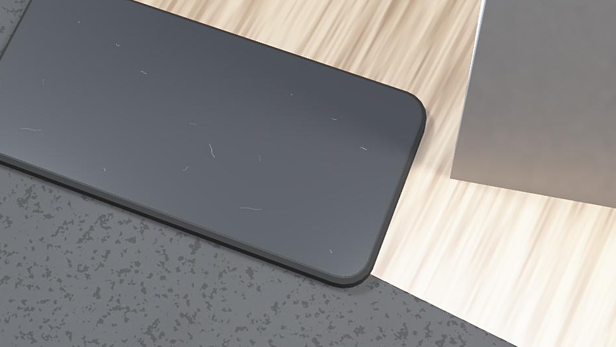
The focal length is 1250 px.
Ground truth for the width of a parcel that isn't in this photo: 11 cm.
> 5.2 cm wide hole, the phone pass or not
No
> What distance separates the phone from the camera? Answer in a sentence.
Relative to the camera, the phone sits at a depth of 42 cm.
